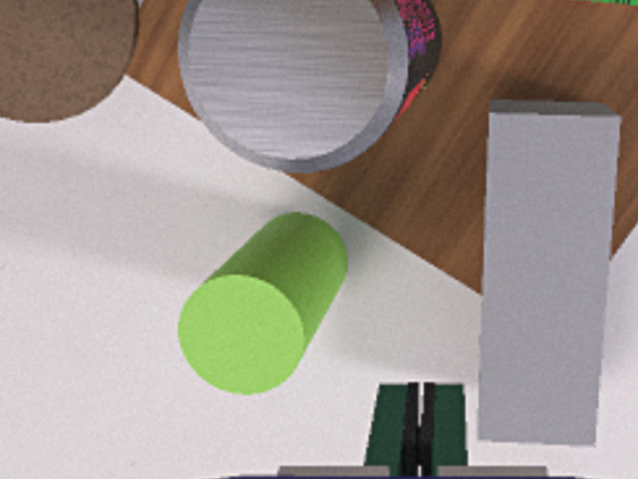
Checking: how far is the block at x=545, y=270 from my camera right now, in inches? 10.6
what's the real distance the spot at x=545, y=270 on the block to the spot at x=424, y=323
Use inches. 2.9
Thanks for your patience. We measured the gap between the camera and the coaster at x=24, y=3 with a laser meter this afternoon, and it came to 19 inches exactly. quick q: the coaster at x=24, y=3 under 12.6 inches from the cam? no
